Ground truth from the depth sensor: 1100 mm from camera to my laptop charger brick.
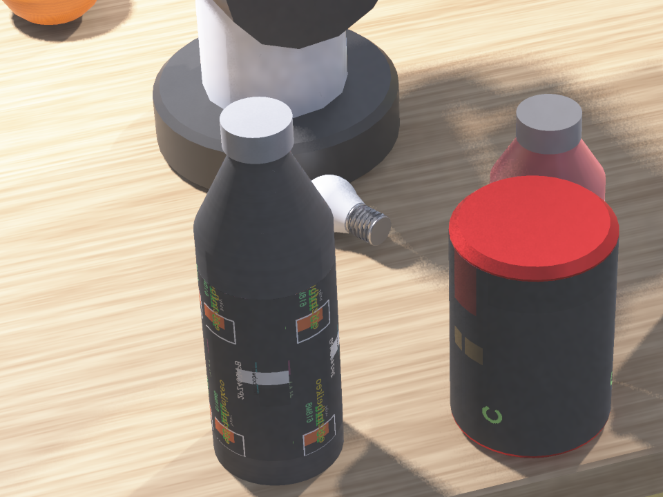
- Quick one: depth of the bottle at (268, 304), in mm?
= 962
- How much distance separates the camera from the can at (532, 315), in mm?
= 977
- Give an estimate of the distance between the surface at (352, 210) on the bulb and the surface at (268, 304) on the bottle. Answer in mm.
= 197
